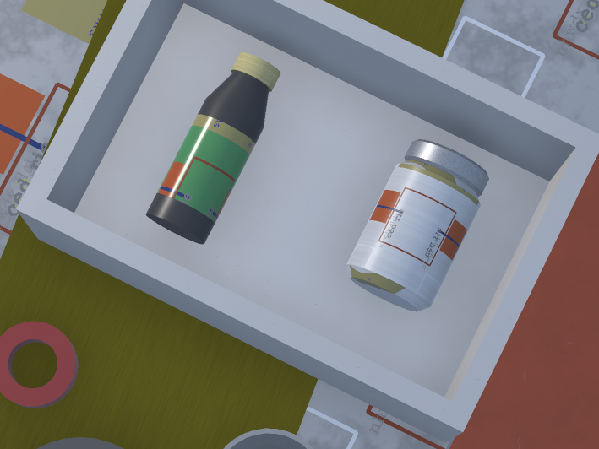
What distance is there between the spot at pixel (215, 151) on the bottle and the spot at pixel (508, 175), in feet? about 0.7 feet
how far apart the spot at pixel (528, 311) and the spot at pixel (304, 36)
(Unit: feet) about 3.3 feet
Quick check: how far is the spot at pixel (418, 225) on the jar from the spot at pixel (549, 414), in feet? about 3.2 feet
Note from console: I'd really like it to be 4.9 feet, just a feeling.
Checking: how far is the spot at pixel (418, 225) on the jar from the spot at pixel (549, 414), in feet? about 3.2 feet
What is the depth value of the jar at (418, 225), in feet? about 4.2 feet
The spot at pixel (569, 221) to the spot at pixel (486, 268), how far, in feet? about 3.1 feet
